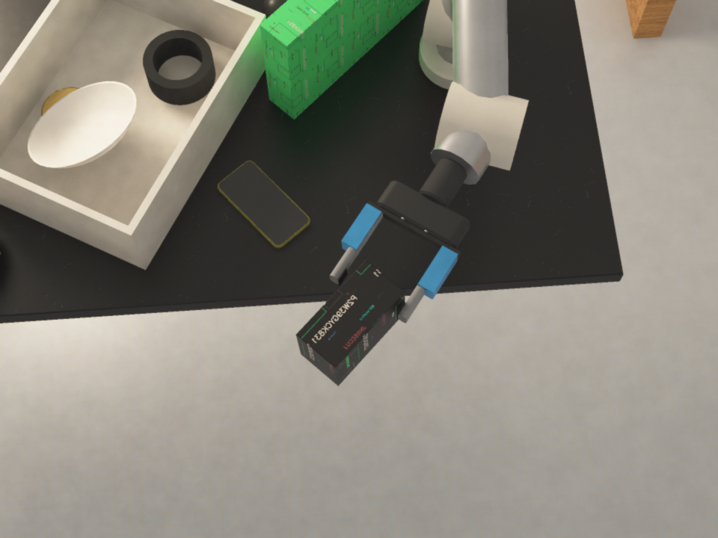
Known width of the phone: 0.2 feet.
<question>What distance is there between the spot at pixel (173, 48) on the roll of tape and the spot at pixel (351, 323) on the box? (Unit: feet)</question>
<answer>It comes to 1.9 feet.</answer>
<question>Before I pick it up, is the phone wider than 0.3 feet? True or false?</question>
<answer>false</answer>
